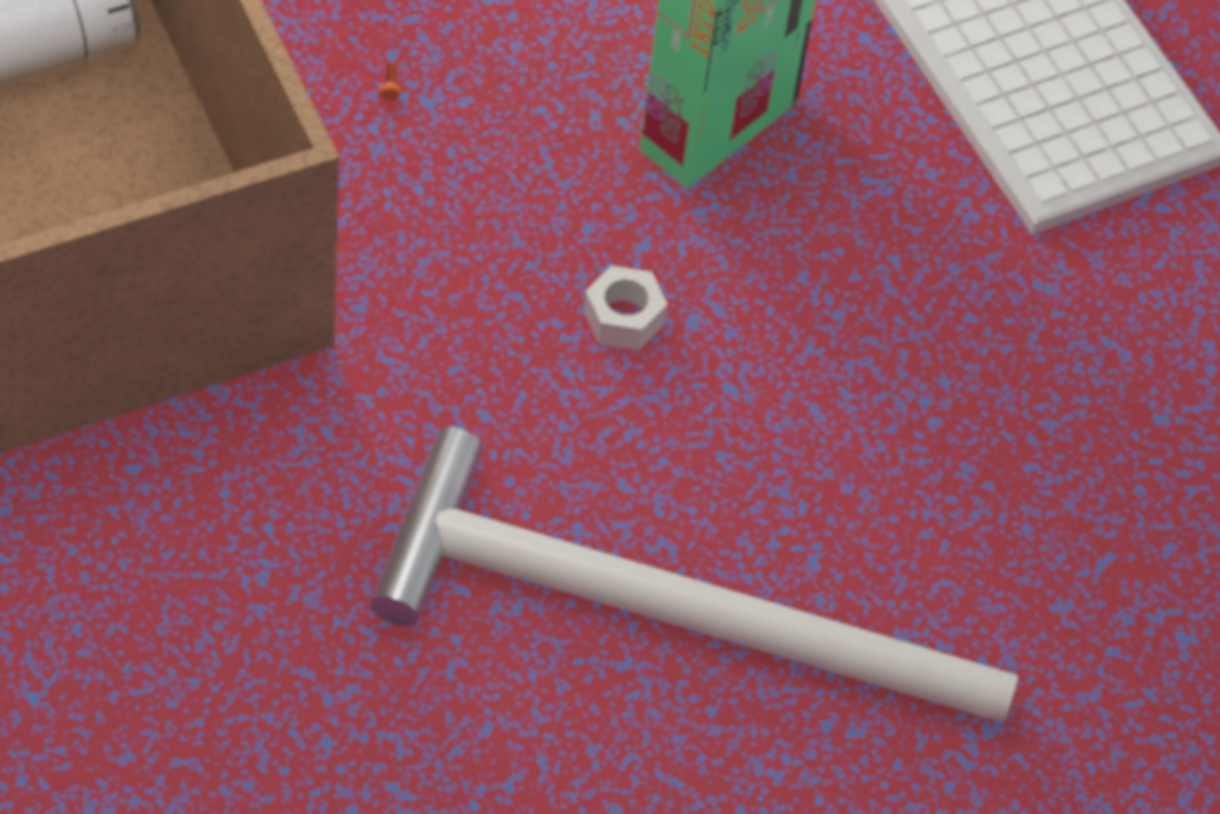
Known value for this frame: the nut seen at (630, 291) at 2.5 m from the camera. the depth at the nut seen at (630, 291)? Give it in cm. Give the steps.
Distance from the camera ~ 250.0 cm (your figure)
So the depth is 250.0 cm.
